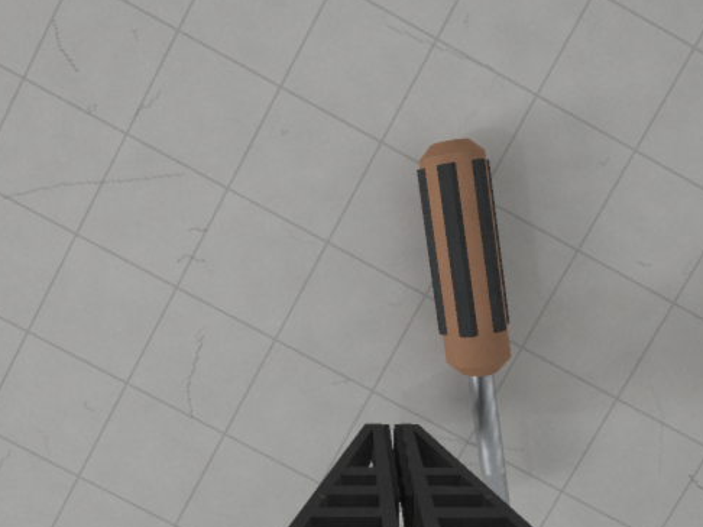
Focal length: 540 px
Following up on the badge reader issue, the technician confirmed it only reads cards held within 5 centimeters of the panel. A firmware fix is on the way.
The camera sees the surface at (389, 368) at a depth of 13 centimeters.
